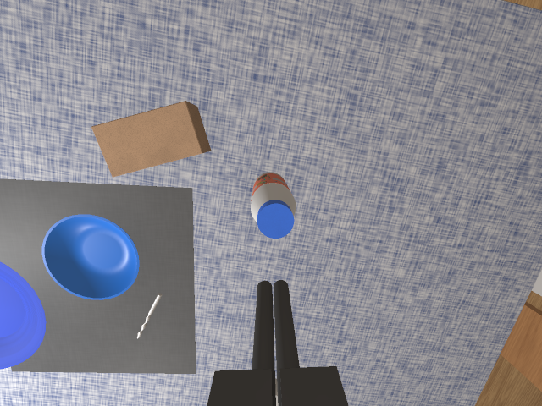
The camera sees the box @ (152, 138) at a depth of 27.2 cm.
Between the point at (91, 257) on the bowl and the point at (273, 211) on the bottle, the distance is 29.7 cm.
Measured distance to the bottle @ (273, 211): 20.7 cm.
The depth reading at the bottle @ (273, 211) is 20.7 cm.
